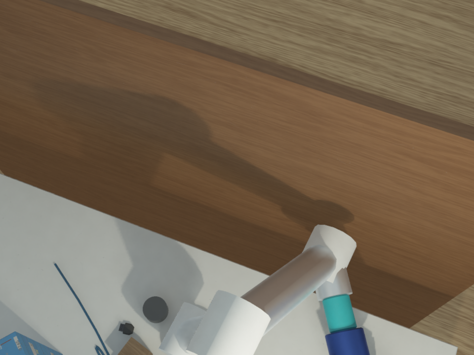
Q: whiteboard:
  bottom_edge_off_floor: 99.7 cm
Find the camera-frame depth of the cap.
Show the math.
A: True size ≈ 4.9 cm
Opposite edges: (146, 300), (164, 318)
Size in pixels = √((164 - 146)² + (318 - 300)²) = 25 px
Focal length ≈ 640 px
Distance = focal length · true size / size in pixels = 640 · 4.9 / 25 = 125.4 cm
